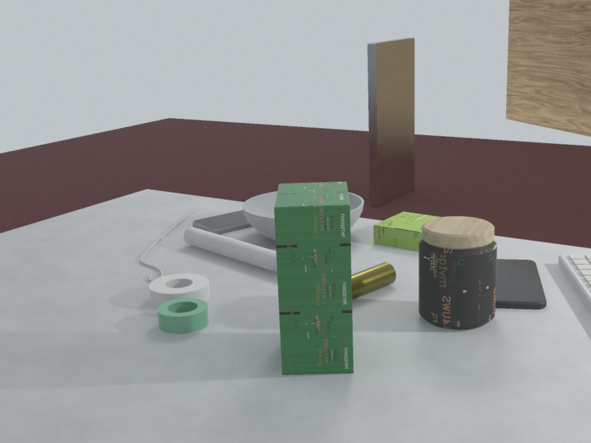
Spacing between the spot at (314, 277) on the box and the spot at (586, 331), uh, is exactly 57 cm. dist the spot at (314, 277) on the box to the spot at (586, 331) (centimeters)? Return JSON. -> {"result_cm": 57}
